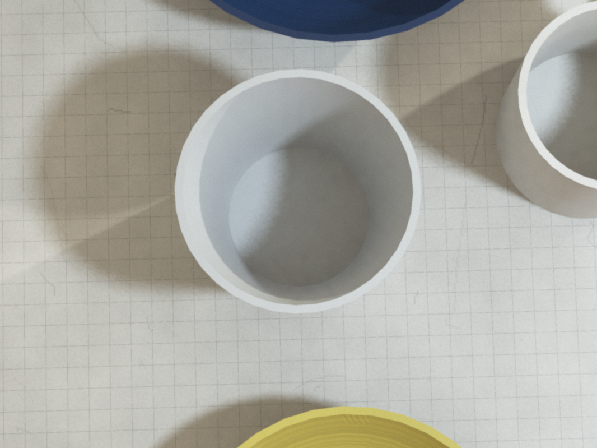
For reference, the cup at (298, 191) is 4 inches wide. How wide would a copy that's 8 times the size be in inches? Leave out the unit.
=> 32
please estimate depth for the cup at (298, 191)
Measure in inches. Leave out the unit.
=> 31.4
